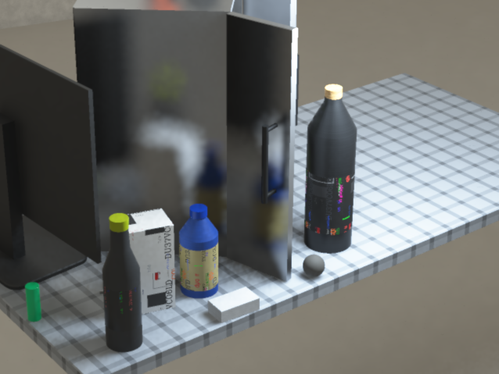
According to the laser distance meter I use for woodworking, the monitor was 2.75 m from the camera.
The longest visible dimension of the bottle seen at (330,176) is 0.41 m.
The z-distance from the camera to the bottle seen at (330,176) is 2.79 m.
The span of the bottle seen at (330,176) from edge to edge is 0.11 m.
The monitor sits 2.75 m from the camera.
